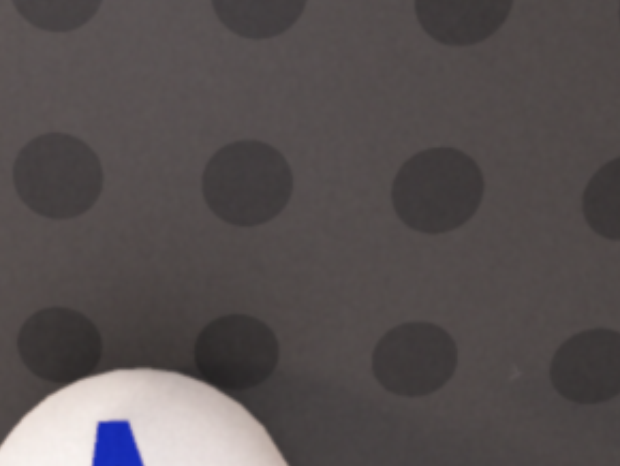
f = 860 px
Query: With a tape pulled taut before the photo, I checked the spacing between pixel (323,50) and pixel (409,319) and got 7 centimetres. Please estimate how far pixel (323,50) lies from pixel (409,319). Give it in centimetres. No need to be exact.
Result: 7 centimetres
